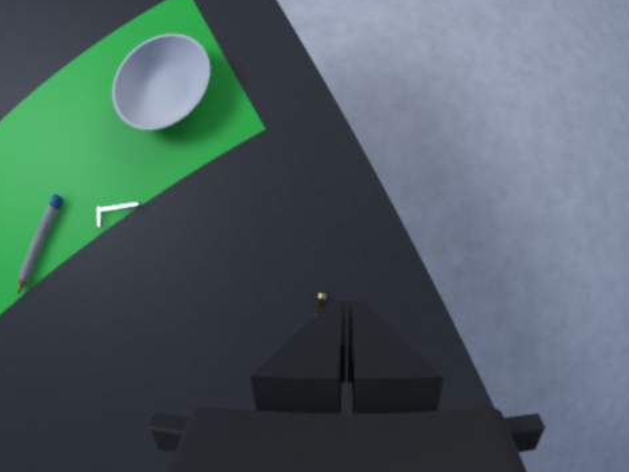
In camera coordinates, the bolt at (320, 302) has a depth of 36.9 centimeters.
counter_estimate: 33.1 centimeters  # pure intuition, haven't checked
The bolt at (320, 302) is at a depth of 36.9 centimeters.
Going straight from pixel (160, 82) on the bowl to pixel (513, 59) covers 130.3 centimeters.
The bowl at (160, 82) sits 38.3 centimeters from the camera.
